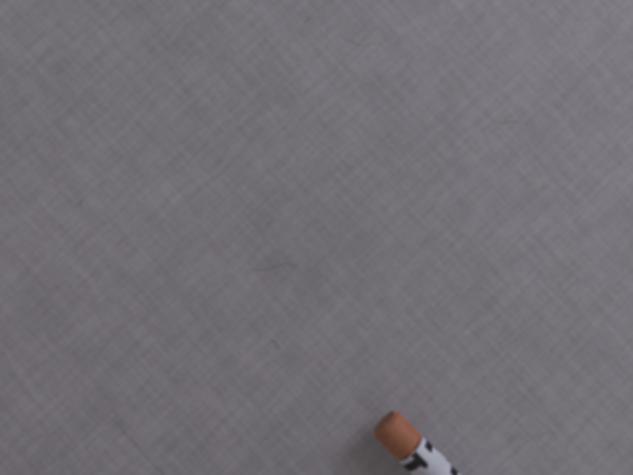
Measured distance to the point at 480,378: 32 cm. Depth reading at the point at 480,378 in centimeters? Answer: 32 cm
